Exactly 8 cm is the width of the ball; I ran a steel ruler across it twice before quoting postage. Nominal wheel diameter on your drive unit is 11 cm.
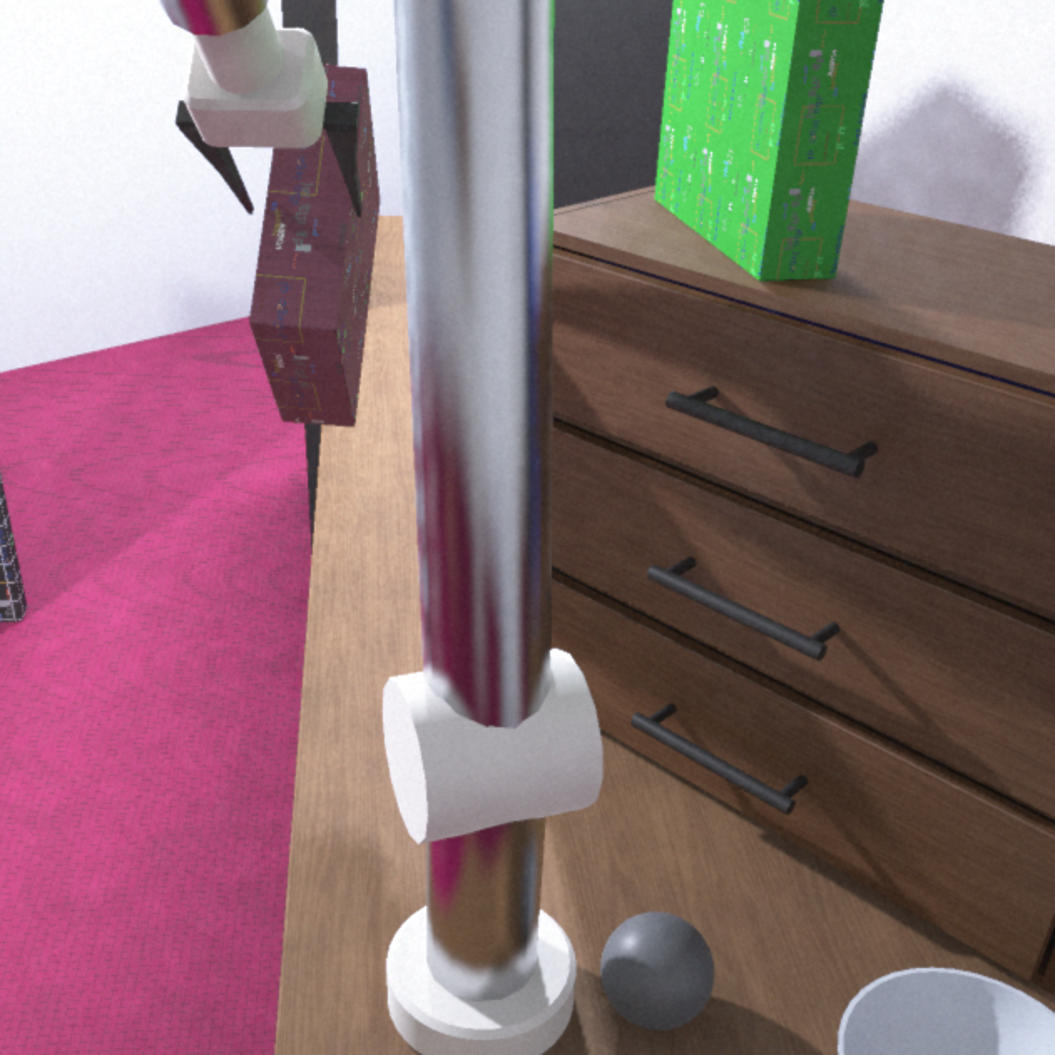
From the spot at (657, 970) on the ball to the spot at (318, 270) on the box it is 64 cm.
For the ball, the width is 8 cm.
